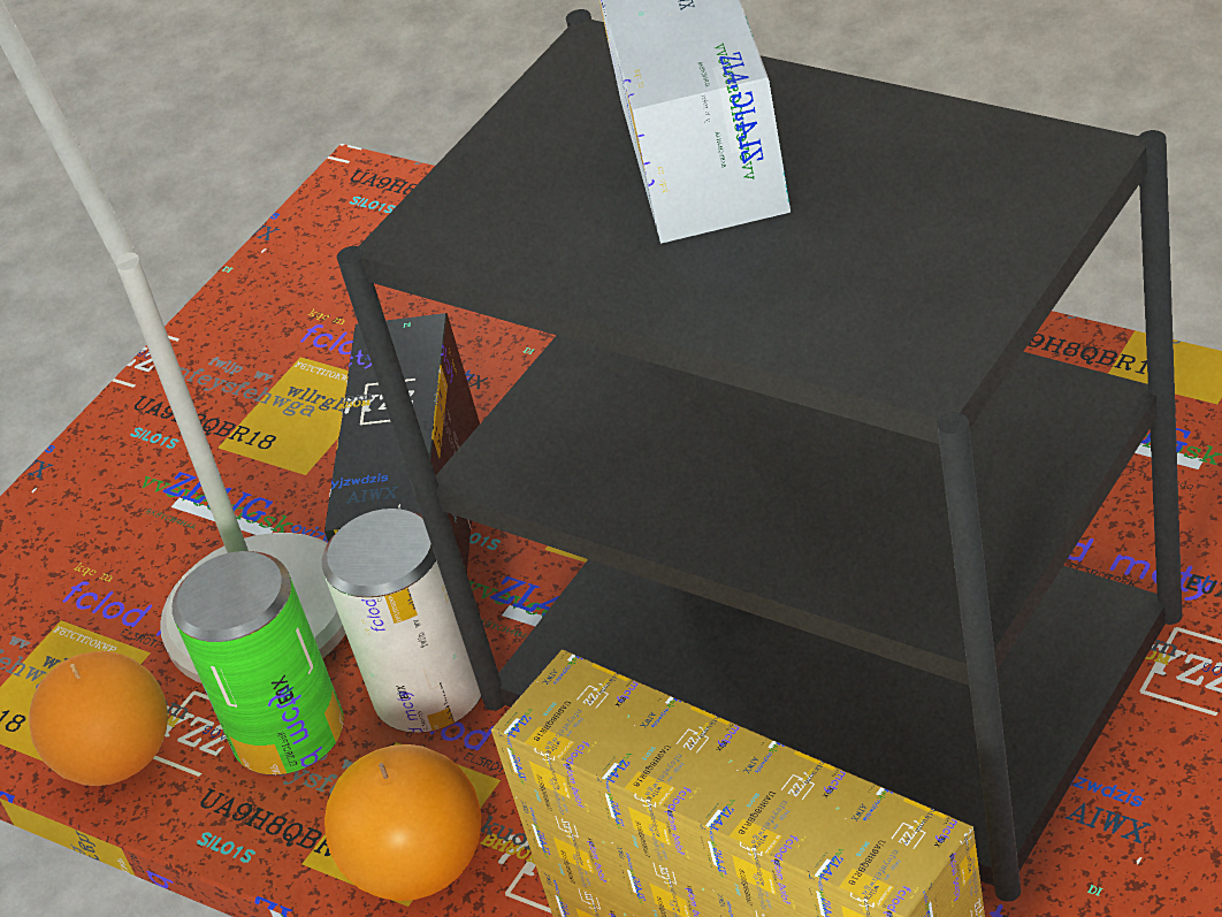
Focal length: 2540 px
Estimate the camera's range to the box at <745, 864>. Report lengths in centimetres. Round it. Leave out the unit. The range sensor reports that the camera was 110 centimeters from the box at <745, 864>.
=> 110
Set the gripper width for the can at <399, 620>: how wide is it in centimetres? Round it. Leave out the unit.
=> 6
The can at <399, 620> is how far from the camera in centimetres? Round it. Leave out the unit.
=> 131
